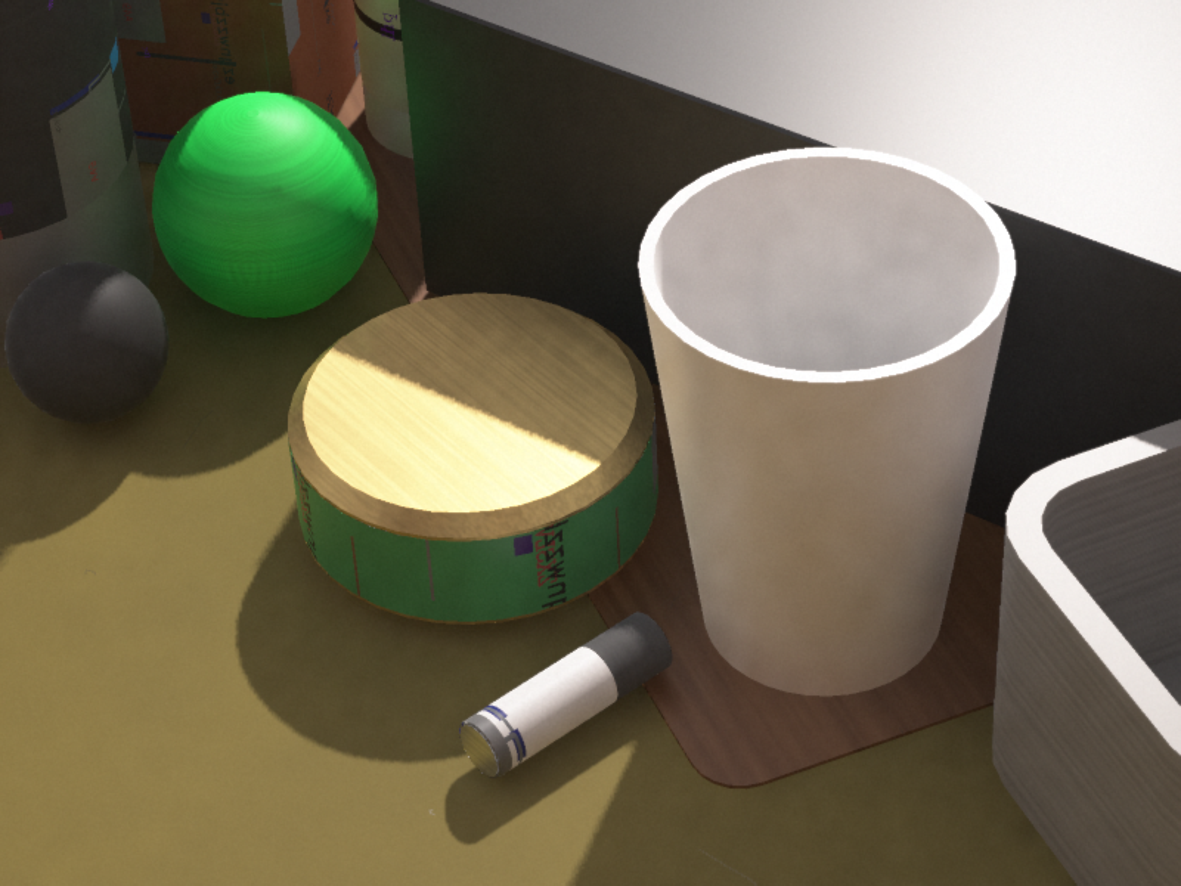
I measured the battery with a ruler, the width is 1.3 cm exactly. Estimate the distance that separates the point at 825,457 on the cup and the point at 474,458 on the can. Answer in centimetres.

9.9 centimetres

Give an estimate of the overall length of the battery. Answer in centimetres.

5 centimetres

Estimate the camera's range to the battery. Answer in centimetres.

66.9 centimetres

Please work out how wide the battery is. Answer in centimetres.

1.3 centimetres

